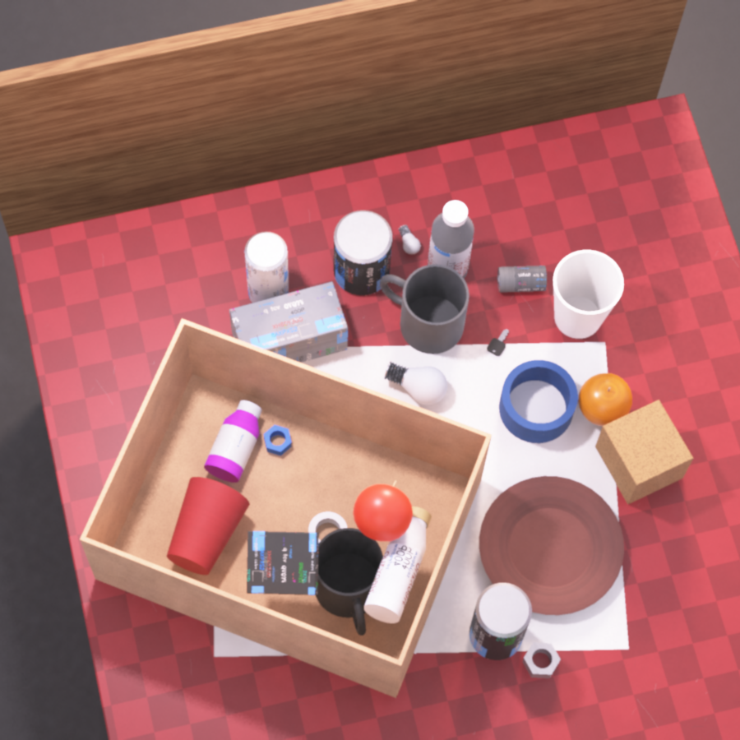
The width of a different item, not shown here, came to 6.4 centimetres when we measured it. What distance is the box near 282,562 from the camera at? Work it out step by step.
True span ≈ 8.3 cm
Edge pixels: (247, 562), (317, 563)
Span in the image = √((317 − 247)² + (563 − 562)²) = 70 px
Focal length ≈ 2020 px
Distance from the camera = focal length × true span / span in the image = 2020 × 8.3 / 70 = 239.5 cm
